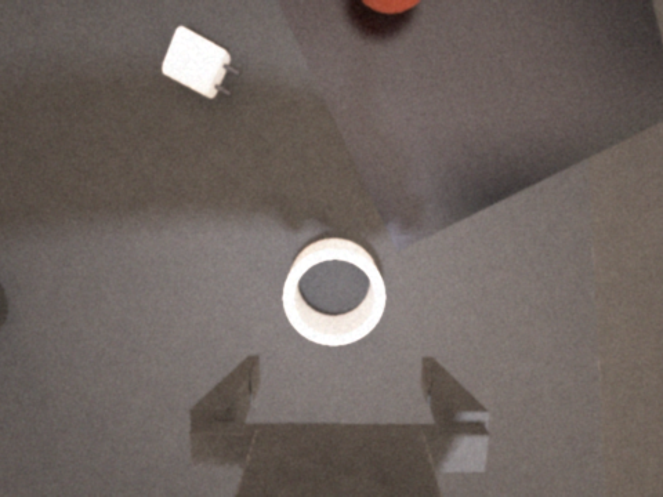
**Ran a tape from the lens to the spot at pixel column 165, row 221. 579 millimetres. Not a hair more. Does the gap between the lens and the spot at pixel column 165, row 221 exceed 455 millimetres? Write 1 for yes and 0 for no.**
1

